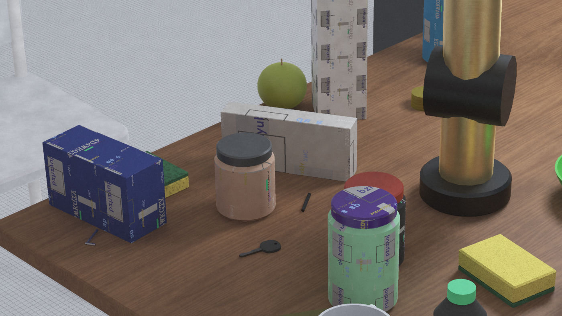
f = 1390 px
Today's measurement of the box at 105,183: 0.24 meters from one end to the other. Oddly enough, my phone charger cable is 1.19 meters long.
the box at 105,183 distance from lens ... 2.4 meters
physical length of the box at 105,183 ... 0.24 meters
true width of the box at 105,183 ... 0.16 meters
